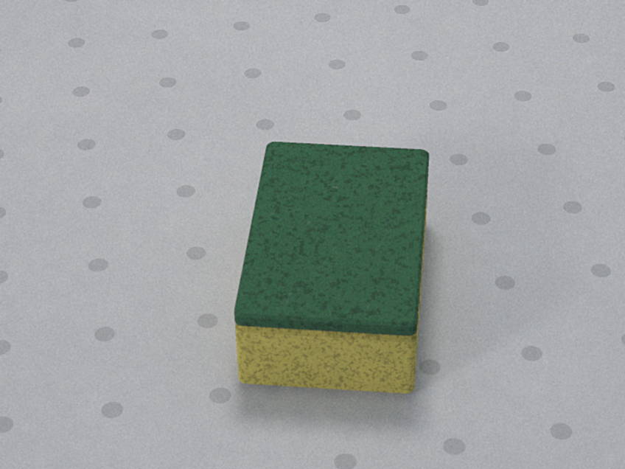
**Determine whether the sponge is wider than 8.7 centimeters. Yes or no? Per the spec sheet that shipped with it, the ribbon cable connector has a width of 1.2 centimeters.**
No.

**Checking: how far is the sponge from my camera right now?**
About 51.7 centimeters.

